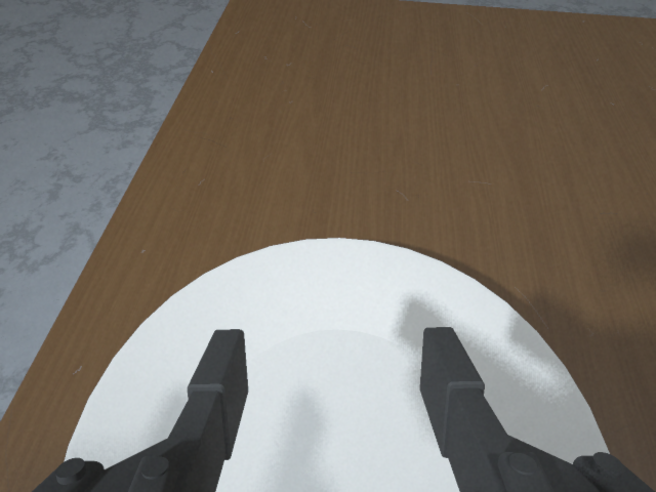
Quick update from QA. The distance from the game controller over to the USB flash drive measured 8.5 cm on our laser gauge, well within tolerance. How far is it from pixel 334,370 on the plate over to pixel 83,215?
143.5 cm

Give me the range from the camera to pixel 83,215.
141.9 cm

